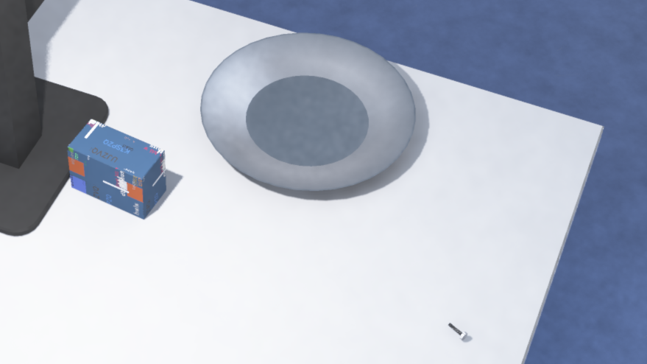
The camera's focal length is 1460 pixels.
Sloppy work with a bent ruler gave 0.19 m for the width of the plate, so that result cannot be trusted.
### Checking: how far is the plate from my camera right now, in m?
It's 1.73 m away.

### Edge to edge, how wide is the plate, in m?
Roughly 0.25 m.

